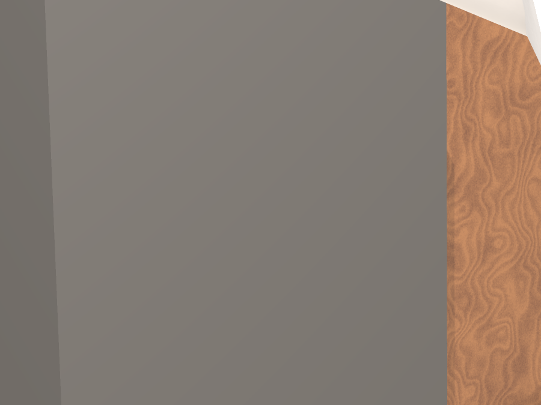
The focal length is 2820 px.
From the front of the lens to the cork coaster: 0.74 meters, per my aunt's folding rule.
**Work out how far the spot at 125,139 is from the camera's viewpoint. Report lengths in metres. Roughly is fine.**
That's 2.2 meters.

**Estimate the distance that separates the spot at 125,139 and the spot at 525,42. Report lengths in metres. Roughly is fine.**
About 0.9 meters.

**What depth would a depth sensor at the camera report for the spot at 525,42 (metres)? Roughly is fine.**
I'd estimate 3 meters.

